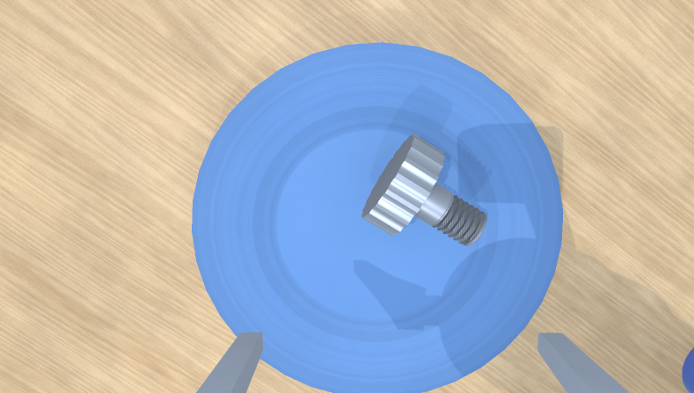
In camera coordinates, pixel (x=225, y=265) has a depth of 22.6 centimetres.
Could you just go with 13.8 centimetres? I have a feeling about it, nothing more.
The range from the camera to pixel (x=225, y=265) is 22.6 centimetres.
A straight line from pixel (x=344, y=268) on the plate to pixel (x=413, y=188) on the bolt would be 8.2 centimetres long.
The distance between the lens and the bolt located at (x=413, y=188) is 17.4 centimetres.
